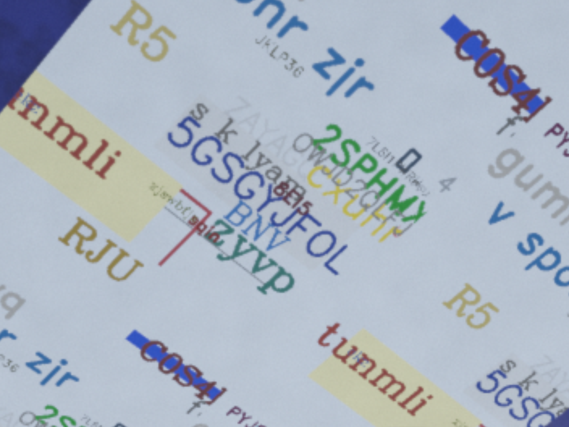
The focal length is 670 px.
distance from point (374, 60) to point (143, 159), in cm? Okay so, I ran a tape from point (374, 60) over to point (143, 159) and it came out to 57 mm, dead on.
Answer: 5.7 centimetres
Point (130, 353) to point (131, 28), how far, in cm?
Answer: approximately 8.7 centimetres
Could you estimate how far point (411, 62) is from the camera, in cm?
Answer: approximately 15.3 centimetres
